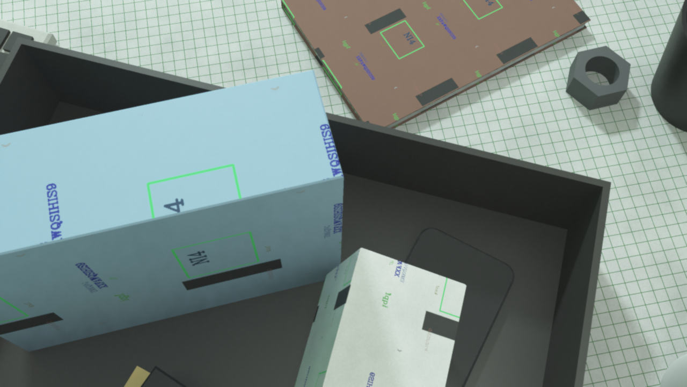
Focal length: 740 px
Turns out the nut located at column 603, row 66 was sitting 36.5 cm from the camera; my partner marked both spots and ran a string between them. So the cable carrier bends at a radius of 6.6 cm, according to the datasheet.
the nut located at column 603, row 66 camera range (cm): 36.5
